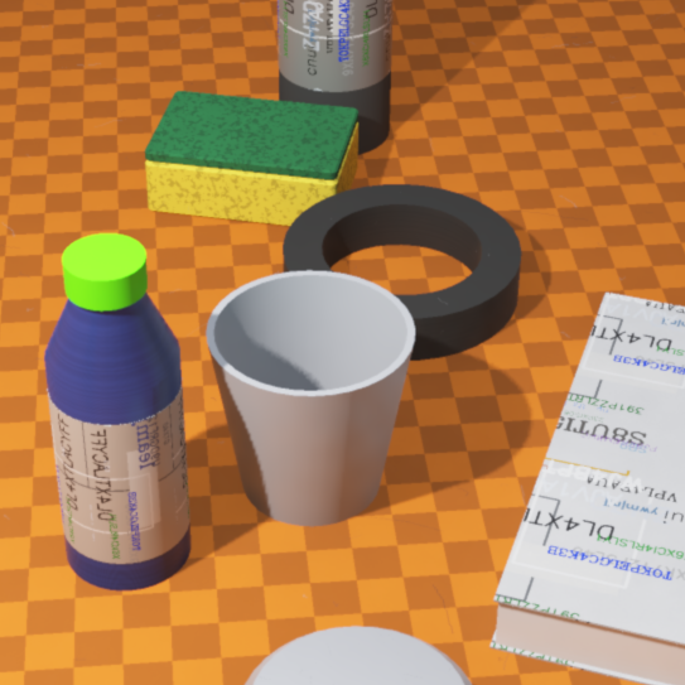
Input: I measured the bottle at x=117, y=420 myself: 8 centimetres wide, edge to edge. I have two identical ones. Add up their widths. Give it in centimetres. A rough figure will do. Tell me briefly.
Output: That comes to 16 centimetres.
